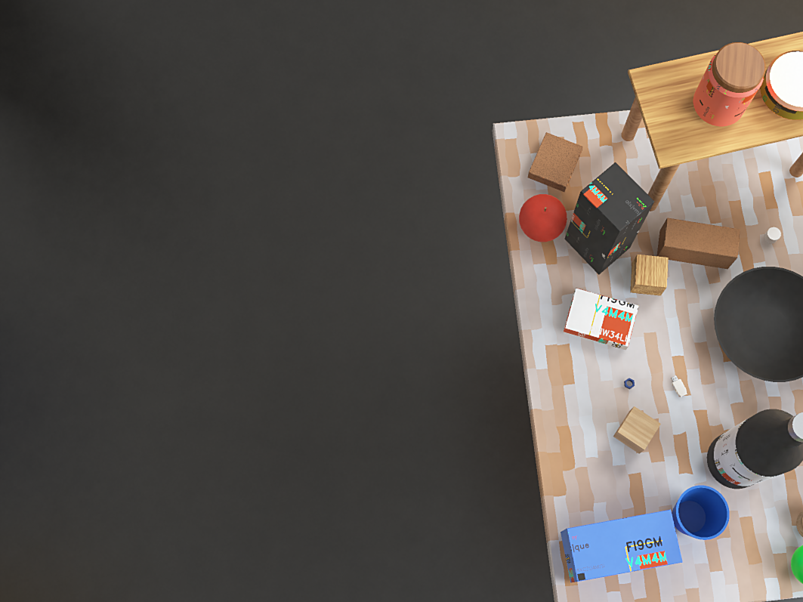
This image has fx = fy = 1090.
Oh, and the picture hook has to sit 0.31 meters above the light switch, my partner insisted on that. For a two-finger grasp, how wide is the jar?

0.06 meters.

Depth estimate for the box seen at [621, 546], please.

1.35 meters.

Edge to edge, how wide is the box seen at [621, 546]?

0.06 meters.

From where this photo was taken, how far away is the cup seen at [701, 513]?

1.44 meters.

